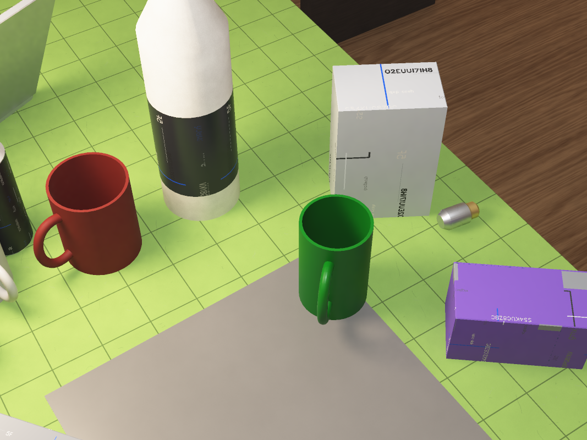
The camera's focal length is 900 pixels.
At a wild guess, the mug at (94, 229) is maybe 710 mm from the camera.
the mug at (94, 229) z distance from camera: 893 mm
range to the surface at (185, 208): 985 mm
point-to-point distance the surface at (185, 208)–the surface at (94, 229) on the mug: 124 mm
